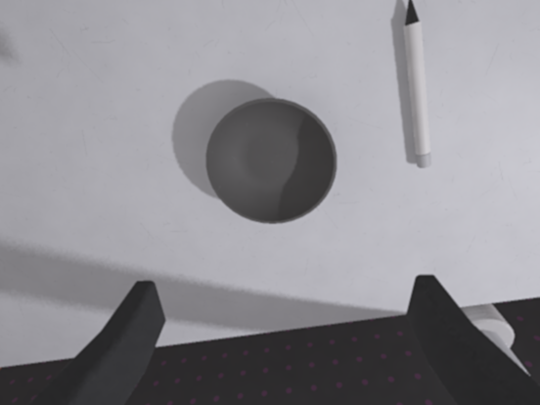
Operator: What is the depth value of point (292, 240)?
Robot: 35.7 cm
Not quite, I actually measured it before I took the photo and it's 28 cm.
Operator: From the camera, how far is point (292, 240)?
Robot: 28 cm
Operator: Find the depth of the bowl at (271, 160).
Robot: 24.5 cm
